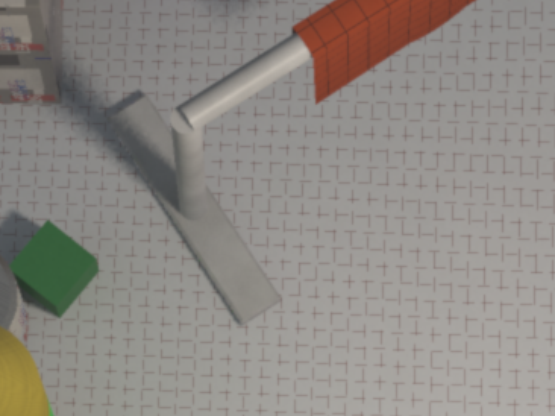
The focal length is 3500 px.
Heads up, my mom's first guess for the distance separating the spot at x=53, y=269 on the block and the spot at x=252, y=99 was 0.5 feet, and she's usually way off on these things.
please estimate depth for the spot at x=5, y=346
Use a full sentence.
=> The distance from the camera to the spot at x=5, y=346 is 6.5 feet.
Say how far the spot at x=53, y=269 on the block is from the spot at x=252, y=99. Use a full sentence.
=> A straight line from the spot at x=53, y=269 on the block to the spot at x=252, y=99 would be 0.6 feet long.
